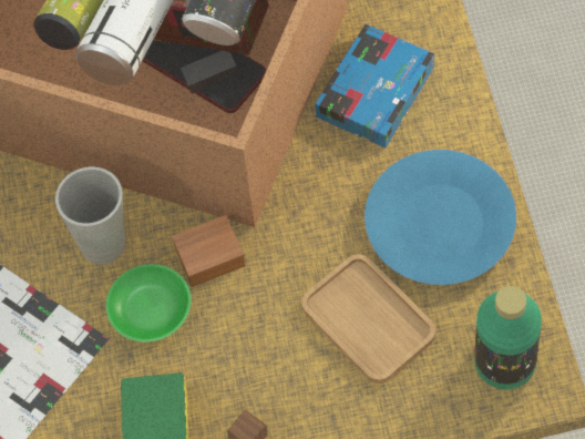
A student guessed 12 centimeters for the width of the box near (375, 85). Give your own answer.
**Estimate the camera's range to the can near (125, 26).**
209 centimeters.

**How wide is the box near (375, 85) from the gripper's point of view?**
9 centimeters.

